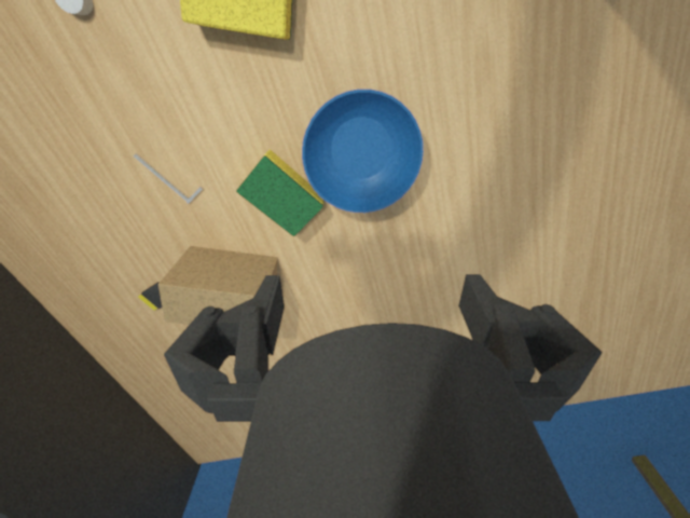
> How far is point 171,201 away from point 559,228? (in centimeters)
52.4
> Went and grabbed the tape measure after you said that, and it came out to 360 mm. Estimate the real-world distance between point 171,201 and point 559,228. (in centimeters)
36
